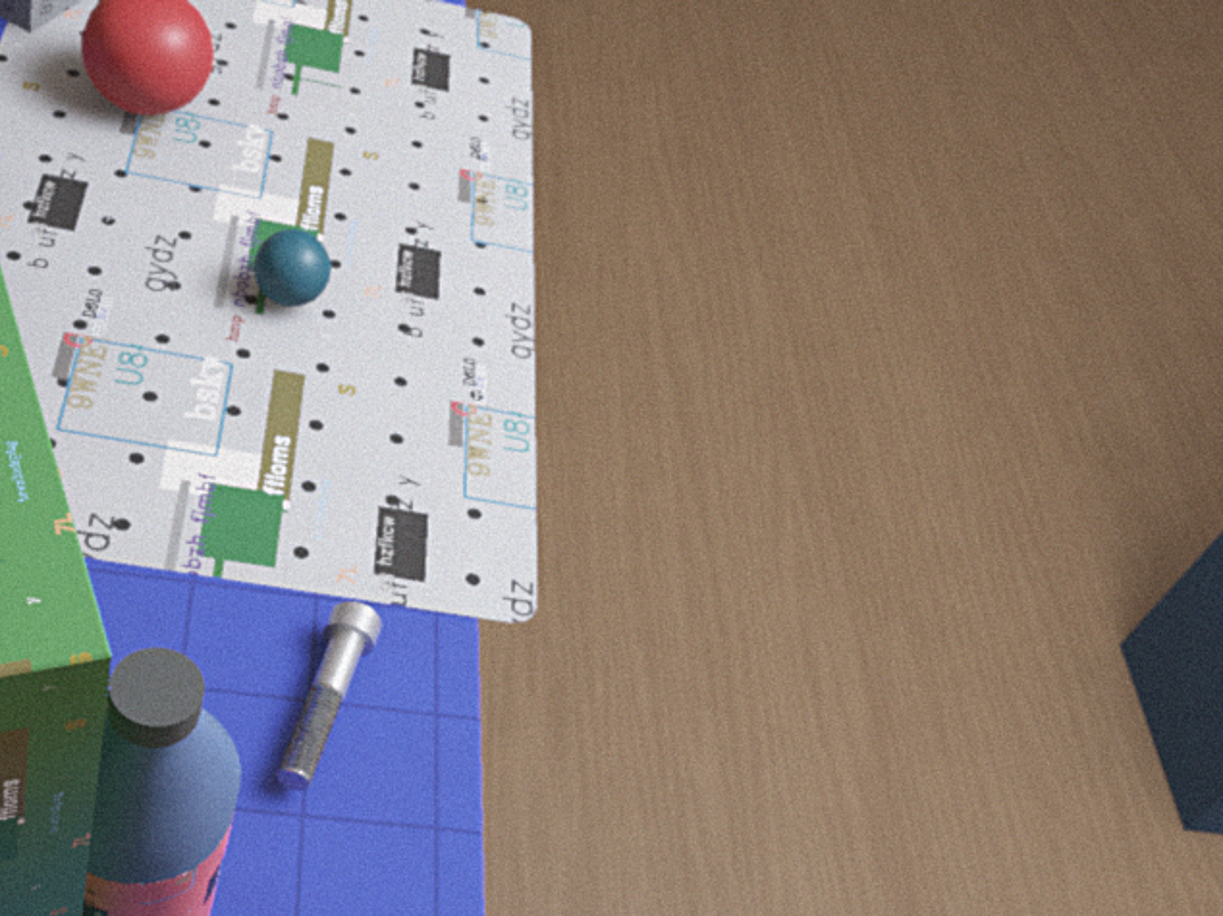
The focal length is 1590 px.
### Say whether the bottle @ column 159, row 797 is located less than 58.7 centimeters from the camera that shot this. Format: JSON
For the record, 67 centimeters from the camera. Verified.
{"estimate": false}

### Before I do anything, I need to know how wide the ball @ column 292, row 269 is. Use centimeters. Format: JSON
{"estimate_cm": 5.4}

